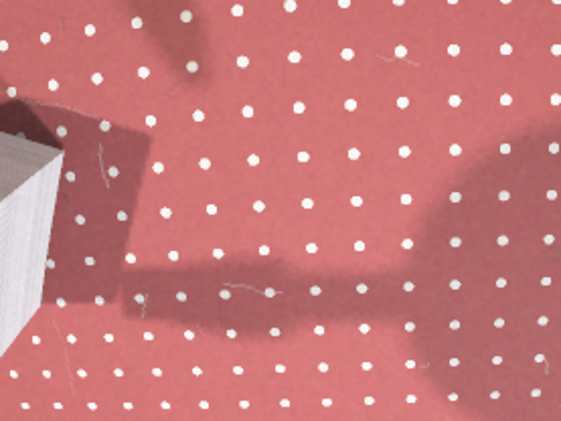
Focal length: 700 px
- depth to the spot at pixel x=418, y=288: 7 inches
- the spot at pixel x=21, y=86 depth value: 6 inches
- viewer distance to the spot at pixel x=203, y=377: 7 inches
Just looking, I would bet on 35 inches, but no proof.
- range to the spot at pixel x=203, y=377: 7 inches
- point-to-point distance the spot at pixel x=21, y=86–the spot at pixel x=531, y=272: 5 inches
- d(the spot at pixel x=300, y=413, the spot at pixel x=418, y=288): 2 inches
